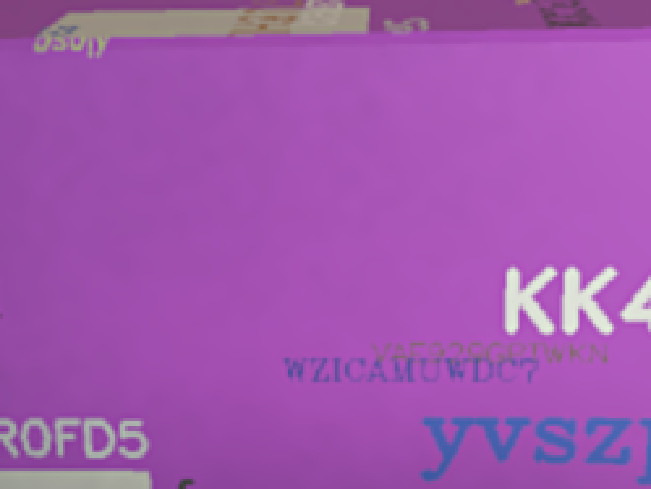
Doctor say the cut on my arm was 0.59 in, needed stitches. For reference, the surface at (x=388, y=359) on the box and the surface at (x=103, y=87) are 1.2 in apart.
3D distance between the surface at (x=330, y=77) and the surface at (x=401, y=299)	0.7 in.
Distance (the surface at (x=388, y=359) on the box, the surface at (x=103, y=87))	1.2 in.
